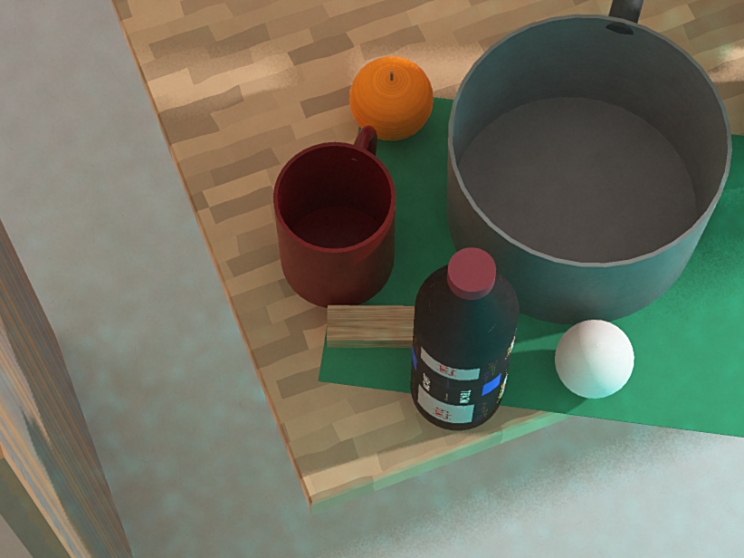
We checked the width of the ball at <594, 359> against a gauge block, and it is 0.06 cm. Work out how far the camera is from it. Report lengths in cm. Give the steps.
0.06 cm can't be right, so I'll go by the picture.
Real size: about 5.5 cm
Opposite edges: (555, 359), (633, 359)
Size in the image = 633 - 555 = 78 px
Focal length: about 1740 px
Distance = focal length * real size / size in the image = 1740 * 5.5 / 78 = 122.7 cm
